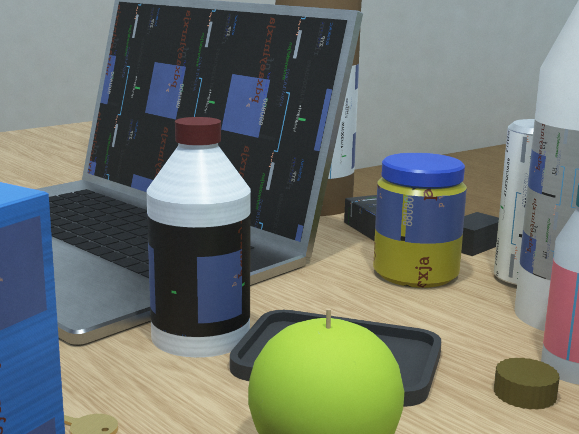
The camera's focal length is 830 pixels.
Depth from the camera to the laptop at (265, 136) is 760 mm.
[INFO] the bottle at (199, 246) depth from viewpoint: 533 mm
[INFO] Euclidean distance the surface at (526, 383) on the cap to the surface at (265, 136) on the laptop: 355 mm
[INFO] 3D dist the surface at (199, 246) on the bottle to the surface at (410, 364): 159 mm
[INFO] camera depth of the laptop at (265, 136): 760 mm
